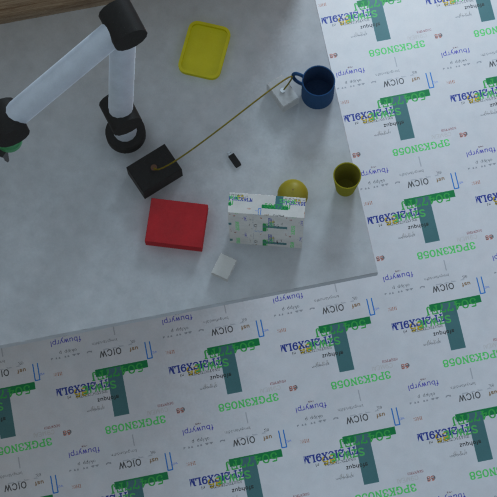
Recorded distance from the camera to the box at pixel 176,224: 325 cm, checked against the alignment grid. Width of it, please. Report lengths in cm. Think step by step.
Depth ≈ 325.0 cm (your figure)
Endpoints: (147, 221), (205, 228)
Apparent size = √((205 - 147)² + (228 - 221)²) = 58 px
Focal length ≈ 1520 px
True size = depth × apparent size / focal length = 325.0 × 58 / 1520 = 12.4 cm
